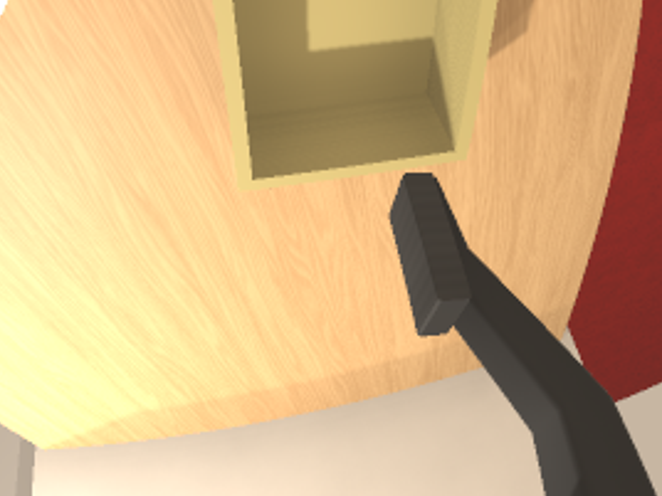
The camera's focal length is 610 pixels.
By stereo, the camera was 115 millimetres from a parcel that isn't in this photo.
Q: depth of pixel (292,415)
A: about 602 millimetres
